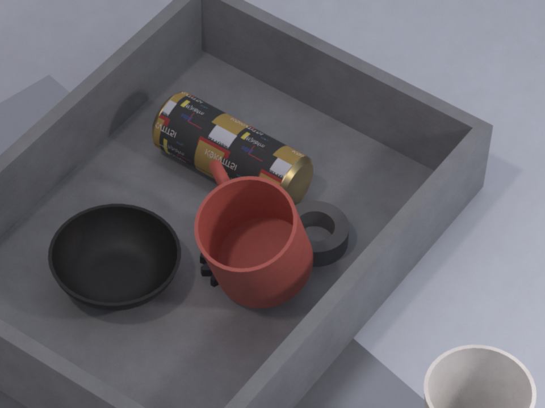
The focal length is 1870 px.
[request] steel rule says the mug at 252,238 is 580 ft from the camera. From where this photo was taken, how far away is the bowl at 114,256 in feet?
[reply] 5 ft
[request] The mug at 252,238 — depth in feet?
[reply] That 580 ft doesn't fit this picture. I'd estimate 5 ft.
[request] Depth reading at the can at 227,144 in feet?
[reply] 5 ft
